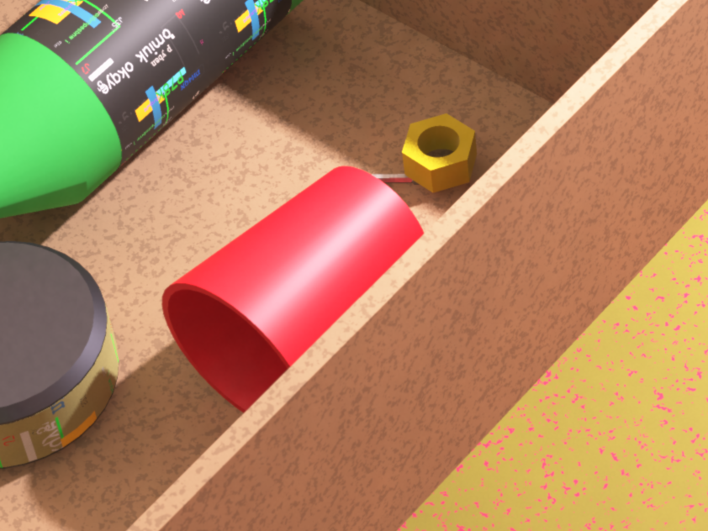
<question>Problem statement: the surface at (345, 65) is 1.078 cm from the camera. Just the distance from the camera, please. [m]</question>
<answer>It looks closer to 1.078 meters, so I'd double-check that 1.078 cm.</answer>
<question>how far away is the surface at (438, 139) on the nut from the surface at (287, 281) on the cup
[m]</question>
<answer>My estimate is 0.135 meters.</answer>
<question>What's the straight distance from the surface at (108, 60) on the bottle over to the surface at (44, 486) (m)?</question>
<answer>The distance is about 0.164 meters.</answer>
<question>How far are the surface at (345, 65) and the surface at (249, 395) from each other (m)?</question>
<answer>My estimate is 0.169 meters.</answer>
